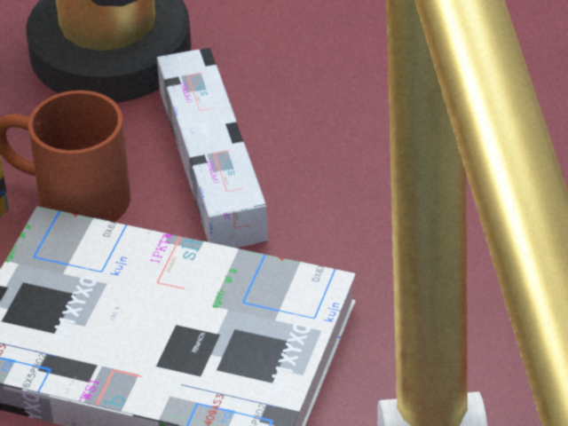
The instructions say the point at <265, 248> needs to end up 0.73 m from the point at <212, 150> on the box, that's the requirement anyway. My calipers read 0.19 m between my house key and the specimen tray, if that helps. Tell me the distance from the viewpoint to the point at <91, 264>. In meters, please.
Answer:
That's 1.46 m.
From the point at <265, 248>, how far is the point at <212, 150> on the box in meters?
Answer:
Around 0.09 m, point to point.
